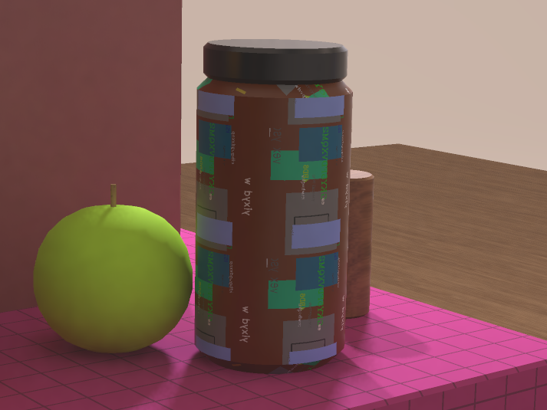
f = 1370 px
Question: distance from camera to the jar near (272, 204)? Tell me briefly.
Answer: Close to 0.575 m.

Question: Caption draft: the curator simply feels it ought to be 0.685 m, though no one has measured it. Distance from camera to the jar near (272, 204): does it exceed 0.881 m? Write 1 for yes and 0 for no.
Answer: 0

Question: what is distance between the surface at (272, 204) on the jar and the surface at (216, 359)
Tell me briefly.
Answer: It comes to 0.077 m.

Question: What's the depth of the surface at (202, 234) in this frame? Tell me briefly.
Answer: The depth is 0.596 m.

